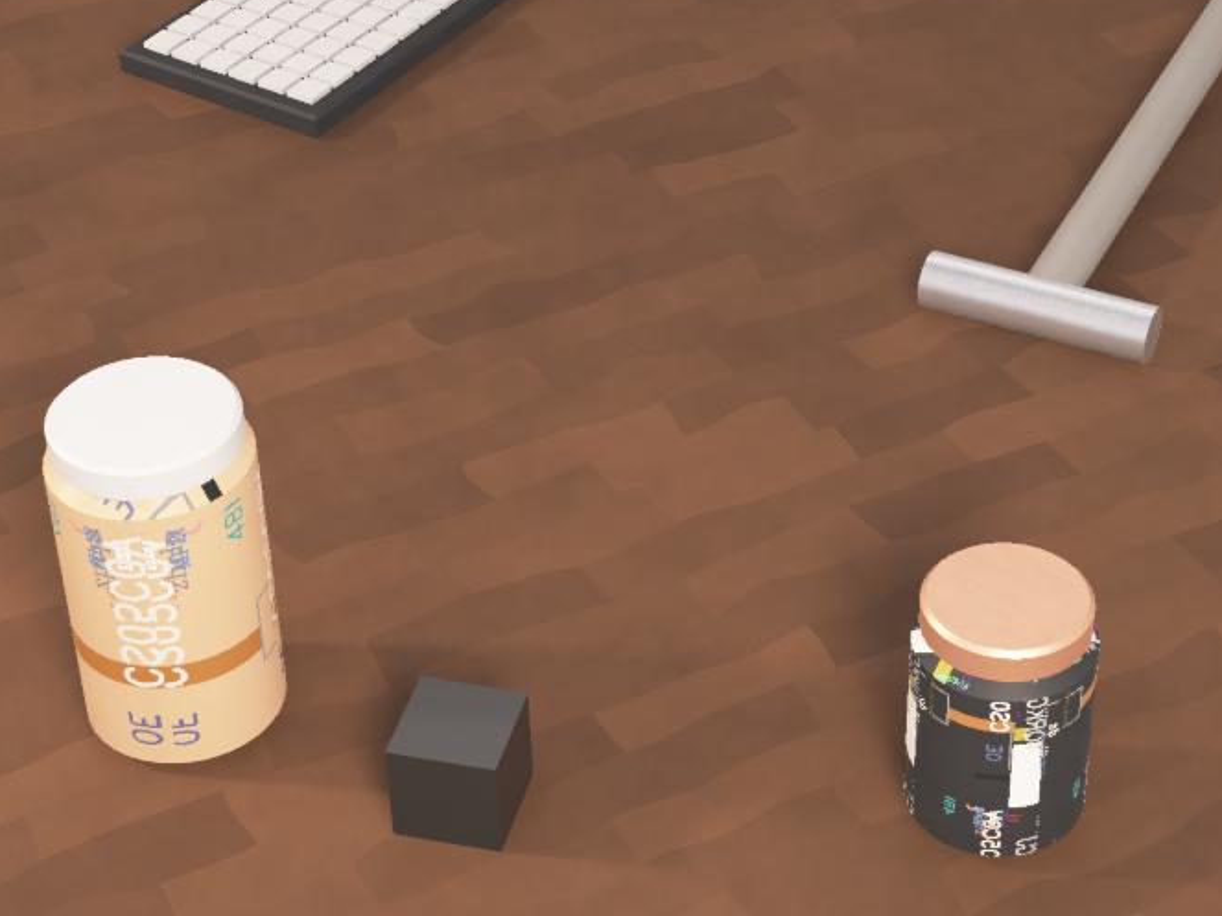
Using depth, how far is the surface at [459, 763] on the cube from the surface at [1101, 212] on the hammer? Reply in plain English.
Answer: A string stretched from the surface at [459, 763] on the cube to the surface at [1101, 212] on the hammer would measure 18.8 inches.
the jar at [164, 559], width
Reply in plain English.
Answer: The span of the jar at [164, 559] from edge to edge is 3 inches.
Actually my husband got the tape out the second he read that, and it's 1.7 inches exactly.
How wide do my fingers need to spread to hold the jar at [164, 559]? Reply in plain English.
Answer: Measured across, the jar at [164, 559] comes to 1.7 inches.
